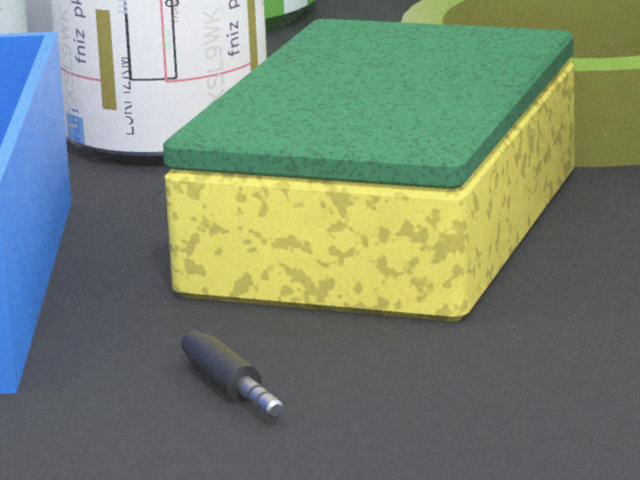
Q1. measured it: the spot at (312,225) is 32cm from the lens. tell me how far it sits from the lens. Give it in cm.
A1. 32cm

